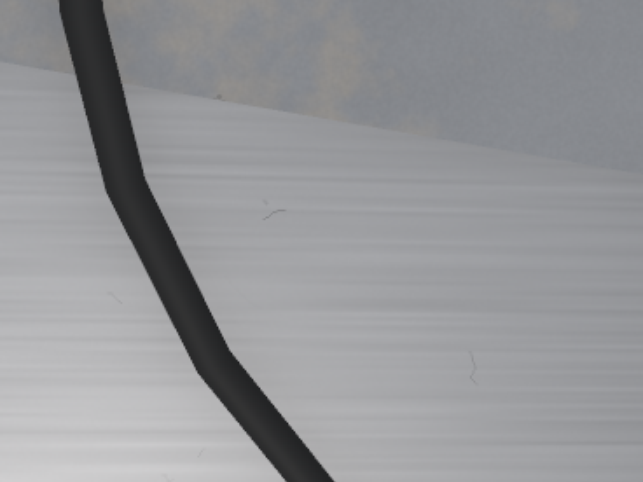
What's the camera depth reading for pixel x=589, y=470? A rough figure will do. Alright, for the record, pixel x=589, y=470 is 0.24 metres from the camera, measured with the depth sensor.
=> 0.24 metres
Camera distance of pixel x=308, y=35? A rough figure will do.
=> 0.21 metres
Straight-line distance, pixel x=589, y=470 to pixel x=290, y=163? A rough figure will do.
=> 0.08 metres
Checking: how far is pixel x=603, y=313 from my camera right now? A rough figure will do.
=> 0.23 metres
